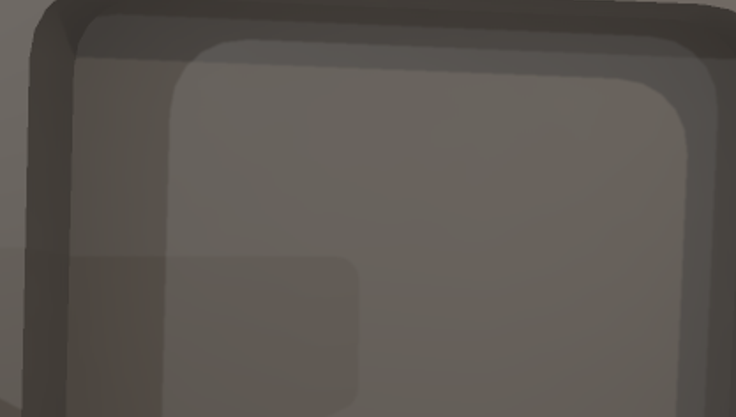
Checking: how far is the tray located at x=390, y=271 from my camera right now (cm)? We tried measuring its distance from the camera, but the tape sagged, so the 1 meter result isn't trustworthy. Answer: approx. 17.1 centimeters
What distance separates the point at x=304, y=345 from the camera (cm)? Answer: approx. 17.3 centimeters
